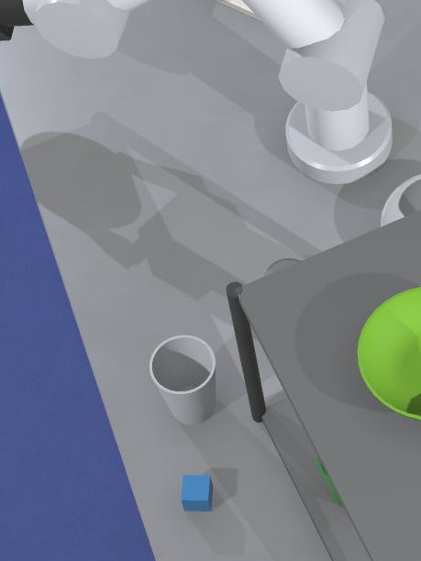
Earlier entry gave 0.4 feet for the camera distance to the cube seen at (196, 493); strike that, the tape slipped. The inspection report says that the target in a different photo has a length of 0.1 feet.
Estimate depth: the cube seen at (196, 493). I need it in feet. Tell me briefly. About 6.1 feet.
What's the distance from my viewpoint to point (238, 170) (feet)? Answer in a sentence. I'd estimate 6.9 feet.
